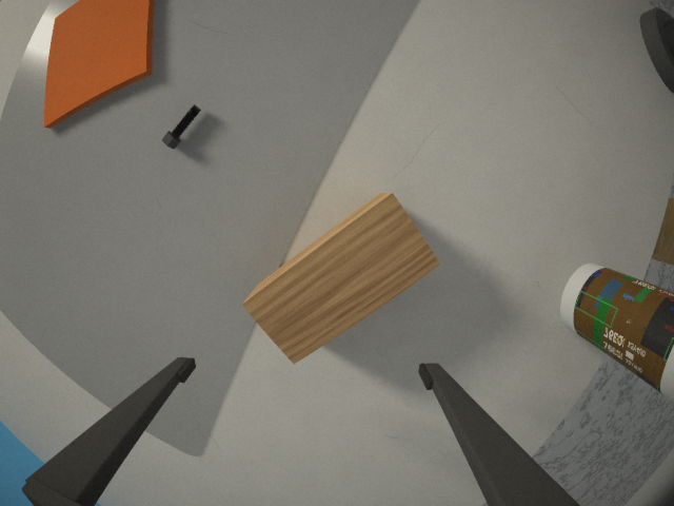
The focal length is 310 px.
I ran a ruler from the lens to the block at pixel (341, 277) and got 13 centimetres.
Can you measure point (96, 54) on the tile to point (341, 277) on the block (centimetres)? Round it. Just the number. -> 22
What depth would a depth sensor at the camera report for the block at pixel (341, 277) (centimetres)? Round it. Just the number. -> 13
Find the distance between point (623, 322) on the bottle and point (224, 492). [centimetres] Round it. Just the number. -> 33
